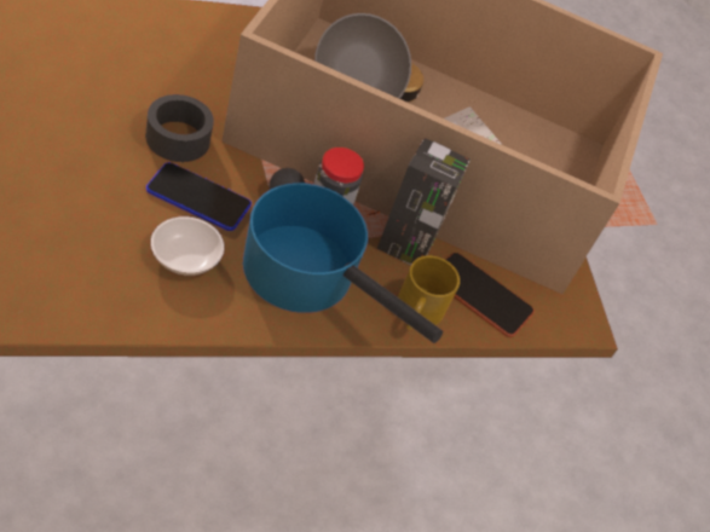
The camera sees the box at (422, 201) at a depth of 152 cm.
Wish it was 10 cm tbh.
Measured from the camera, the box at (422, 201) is 152 cm away.
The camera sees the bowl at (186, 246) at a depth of 154 cm.
